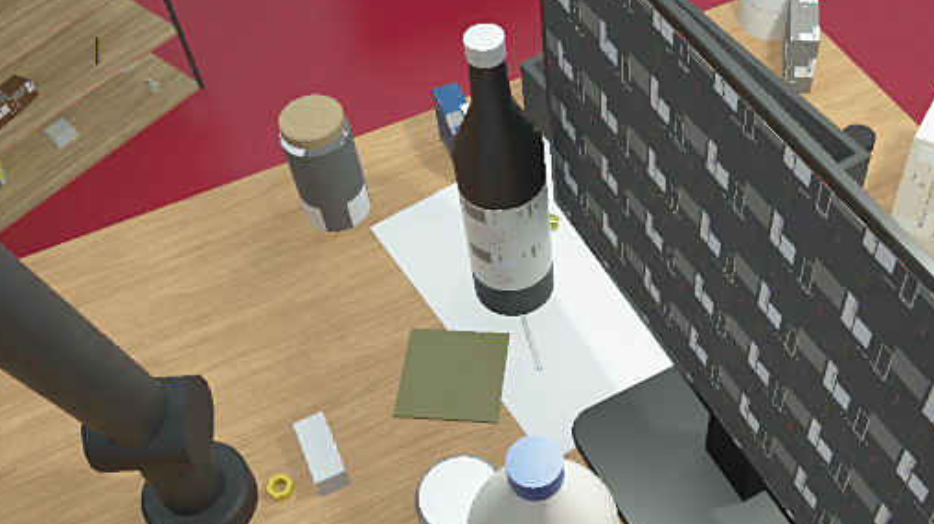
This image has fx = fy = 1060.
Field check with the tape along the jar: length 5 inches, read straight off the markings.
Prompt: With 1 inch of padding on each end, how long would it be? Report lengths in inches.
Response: 7 inches

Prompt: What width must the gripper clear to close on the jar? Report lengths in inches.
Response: 2 inches

